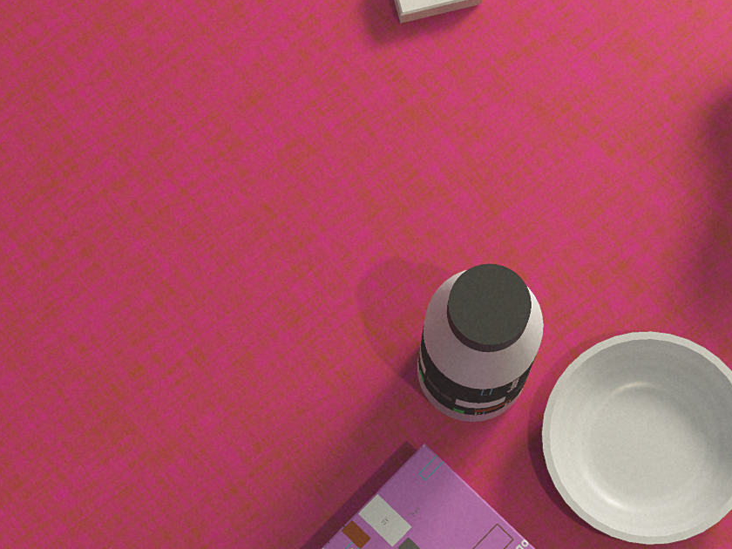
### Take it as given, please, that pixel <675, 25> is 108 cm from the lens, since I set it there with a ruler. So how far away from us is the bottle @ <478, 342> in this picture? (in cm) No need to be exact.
That's 93 cm.

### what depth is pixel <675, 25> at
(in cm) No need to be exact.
It's 108 cm, as stated.

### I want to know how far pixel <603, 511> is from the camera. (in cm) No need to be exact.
That's 102 cm.

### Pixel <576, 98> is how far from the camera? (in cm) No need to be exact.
The depth is 107 cm.

